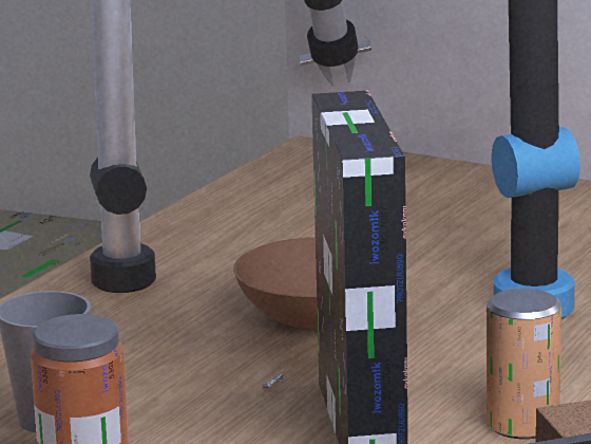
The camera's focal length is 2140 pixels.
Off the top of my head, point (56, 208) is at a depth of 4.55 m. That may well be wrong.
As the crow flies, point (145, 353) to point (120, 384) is 0.29 m.
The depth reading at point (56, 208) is 5.05 m.
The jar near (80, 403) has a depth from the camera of 1.81 m.
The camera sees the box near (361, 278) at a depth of 1.8 m.
